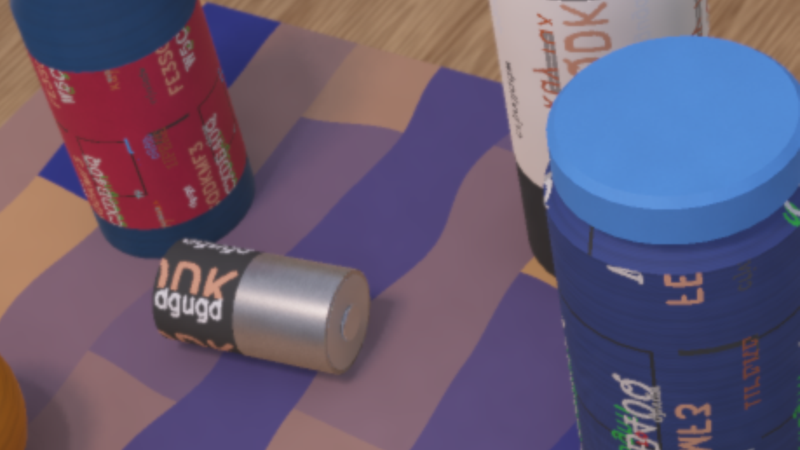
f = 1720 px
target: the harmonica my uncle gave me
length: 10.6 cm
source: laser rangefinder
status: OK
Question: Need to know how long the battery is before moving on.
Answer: 6.8 cm

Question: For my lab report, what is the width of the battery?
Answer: 3.2 cm

